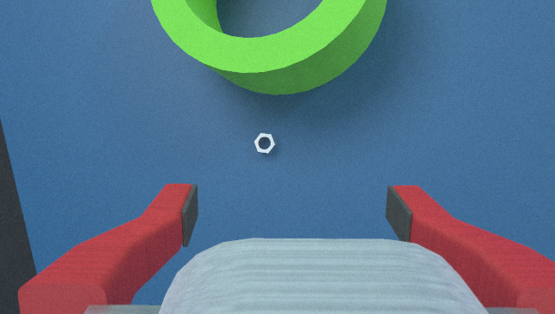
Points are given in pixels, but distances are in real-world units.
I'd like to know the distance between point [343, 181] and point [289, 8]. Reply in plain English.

They're about 9.4 centimetres apart.

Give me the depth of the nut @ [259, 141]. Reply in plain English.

Estimated at 25.2 centimetres.

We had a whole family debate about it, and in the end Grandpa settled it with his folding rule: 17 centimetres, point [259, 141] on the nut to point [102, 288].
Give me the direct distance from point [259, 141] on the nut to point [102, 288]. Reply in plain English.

It's 17 centimetres.

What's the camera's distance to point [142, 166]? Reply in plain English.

28.9 centimetres.

